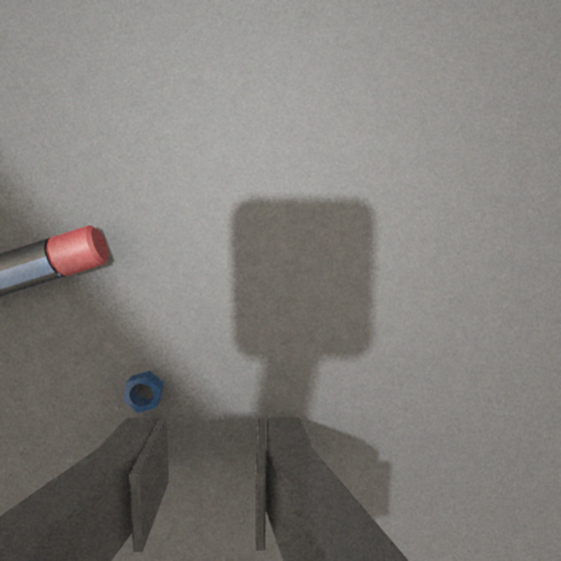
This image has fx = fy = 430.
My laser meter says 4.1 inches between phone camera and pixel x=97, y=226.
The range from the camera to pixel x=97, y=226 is 4.1 inches.
